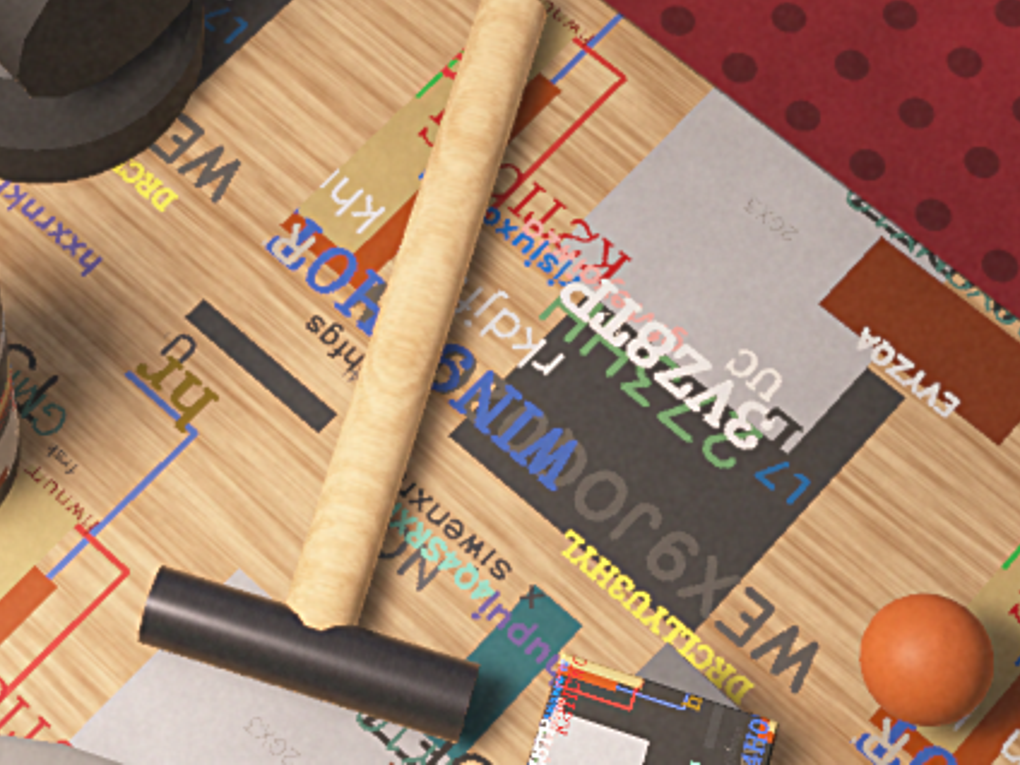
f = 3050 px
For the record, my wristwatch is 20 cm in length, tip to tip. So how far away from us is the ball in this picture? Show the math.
True span ≈ 4.1 cm
Edges: (860, 659), (992, 659)
Span in pixels = 992 − 860 = 132 px
Depth = focal length × true span / span in pixels = 3050 × 4.1 / 132 = 94.7 cm
